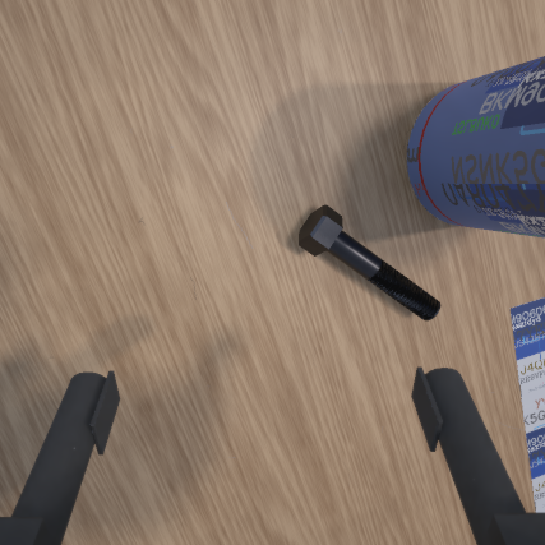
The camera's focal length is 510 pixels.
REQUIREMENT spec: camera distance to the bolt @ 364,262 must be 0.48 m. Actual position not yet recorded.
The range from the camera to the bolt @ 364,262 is 0.23 m.
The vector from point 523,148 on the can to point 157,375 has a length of 0.17 m.
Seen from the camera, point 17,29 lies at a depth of 0.2 m.
